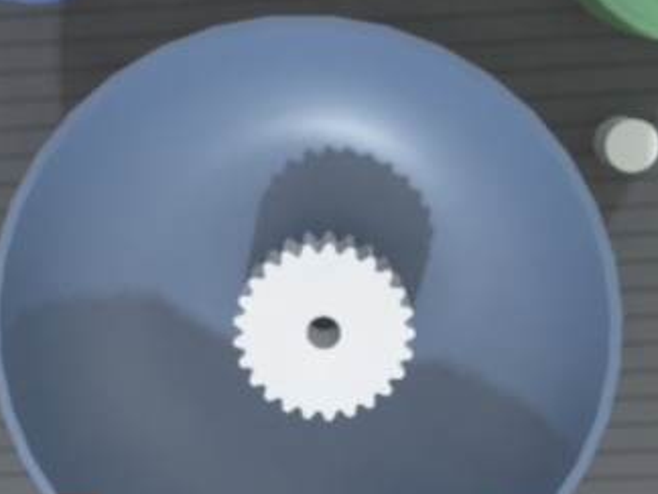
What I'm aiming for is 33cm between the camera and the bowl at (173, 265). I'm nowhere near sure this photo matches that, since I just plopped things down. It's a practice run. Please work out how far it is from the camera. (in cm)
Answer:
27.1cm
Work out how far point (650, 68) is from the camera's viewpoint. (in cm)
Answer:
26.3cm
